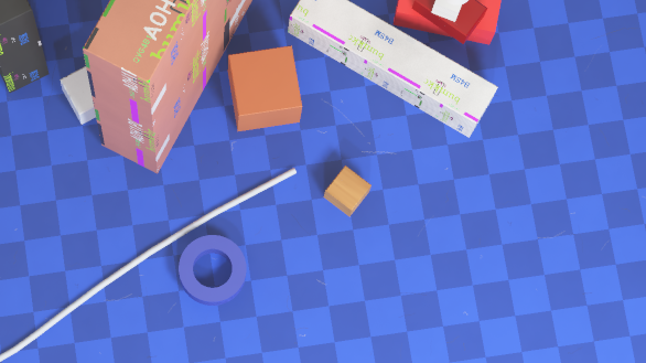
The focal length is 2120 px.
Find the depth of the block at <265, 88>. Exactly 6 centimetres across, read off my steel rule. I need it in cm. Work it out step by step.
Real span = 6.0 cm (as stated)
Edge pixels: (232, 93), (297, 83)
Apparent span = √((297 − 232)² + (93 − 83)²) = 66 px
Distance from the camera = focal length × real span ÷ apparent span = 2120 × 6.0 ÷ 66 = 192.7 cm
